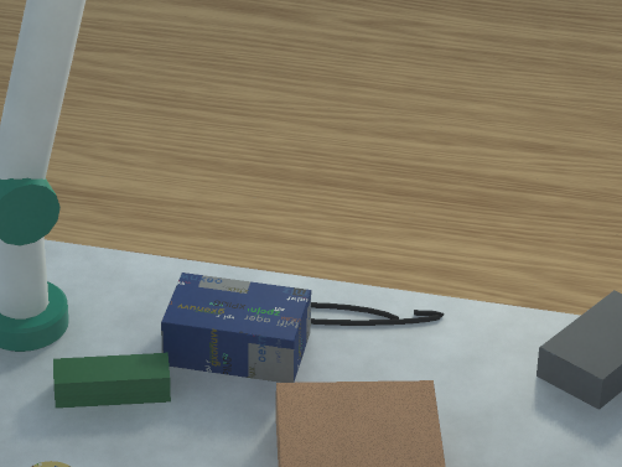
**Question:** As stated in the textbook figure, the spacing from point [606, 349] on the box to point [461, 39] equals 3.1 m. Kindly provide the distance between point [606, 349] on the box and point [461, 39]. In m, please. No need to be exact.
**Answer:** 3.1 m.

